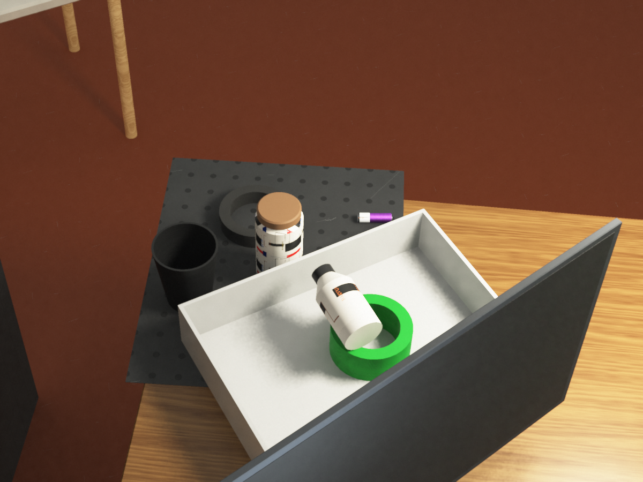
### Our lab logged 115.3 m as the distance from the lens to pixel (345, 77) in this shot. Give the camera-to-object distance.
115.3 m can't be right. It looks like about 115.3in.

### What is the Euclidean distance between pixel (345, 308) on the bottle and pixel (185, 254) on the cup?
They're about 10.4in apart.

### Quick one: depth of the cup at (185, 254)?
It's about 61.5in away.

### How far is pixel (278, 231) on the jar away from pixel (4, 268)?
About 45.5in apart.

